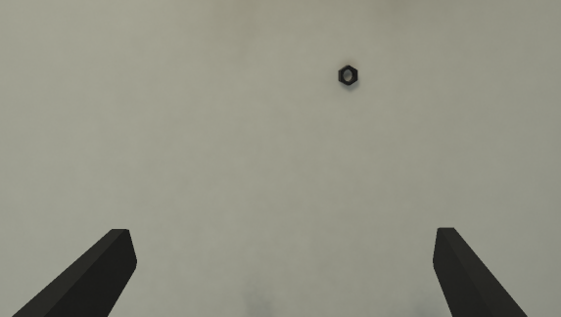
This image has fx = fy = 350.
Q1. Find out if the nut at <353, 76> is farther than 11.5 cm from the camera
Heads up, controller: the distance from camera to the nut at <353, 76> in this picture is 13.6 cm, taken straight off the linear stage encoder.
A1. Yes

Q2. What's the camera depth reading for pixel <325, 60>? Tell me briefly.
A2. 13.6 cm from the camera.

